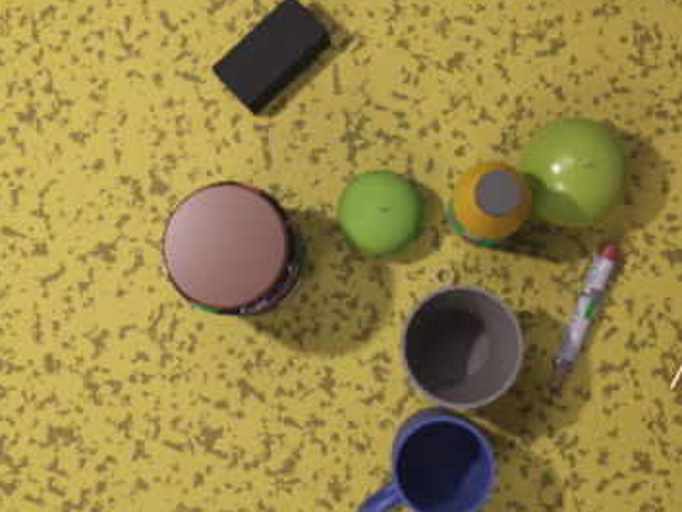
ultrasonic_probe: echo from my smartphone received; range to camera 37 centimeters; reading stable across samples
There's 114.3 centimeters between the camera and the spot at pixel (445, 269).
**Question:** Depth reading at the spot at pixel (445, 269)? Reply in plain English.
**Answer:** The answer is 114.3 centimeters.

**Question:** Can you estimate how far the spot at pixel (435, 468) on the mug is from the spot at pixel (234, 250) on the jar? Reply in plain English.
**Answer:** It comes to 32.8 centimeters.

